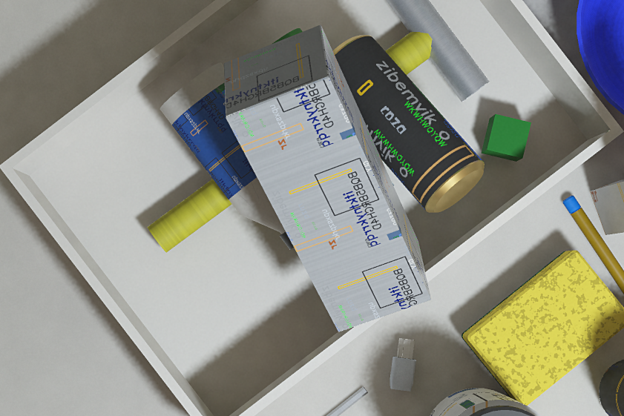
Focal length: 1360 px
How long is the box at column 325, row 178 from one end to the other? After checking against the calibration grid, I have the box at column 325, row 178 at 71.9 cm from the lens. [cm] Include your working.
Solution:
Depth ≈ 71.9 cm (your figure)
Edge pixels: (262, 47), (383, 316)
Size in the image = √((383 - 262)² + (316 - 47)²) = 295 px
Real size = depth · size in the image / focal length = 71.9 · 295 / 1360 = 15.6 cm
